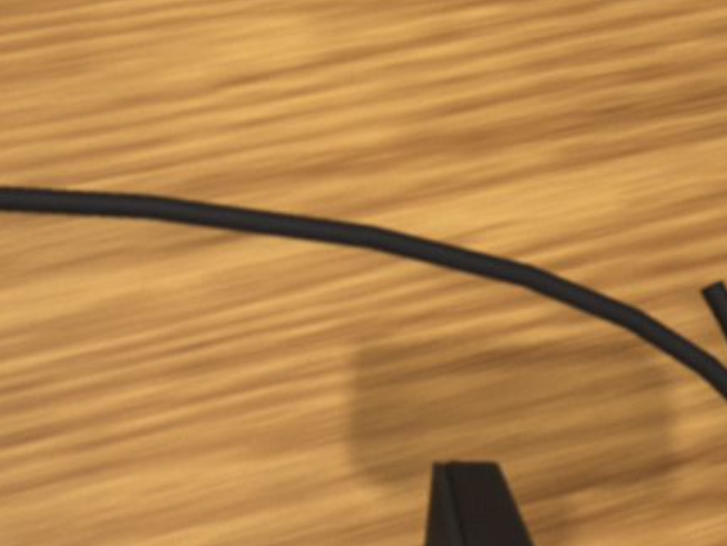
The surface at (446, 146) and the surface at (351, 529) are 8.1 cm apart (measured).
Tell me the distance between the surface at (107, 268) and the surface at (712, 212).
around 13.1 cm

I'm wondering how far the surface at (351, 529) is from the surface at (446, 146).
8.1 cm

